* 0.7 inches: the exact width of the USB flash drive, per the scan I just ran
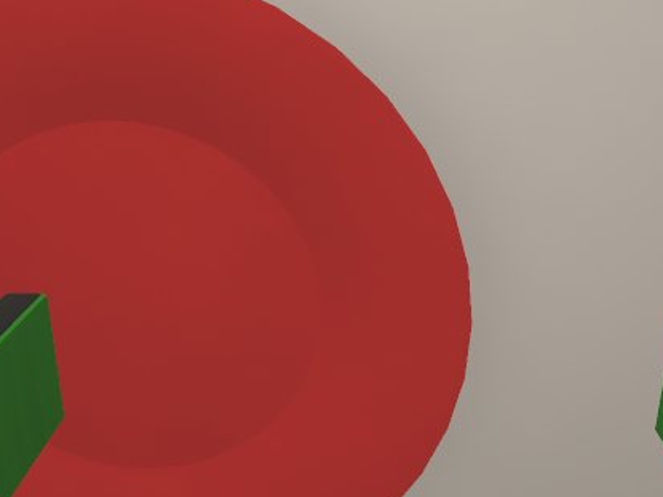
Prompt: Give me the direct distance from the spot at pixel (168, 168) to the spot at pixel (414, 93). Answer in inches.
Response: ~3 inches

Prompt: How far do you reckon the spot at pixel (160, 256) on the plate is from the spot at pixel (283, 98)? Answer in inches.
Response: ~2.6 inches

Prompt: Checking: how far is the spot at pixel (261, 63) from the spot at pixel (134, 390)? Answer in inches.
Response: ~4.7 inches

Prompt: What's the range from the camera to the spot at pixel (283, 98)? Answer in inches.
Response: ~7.4 inches

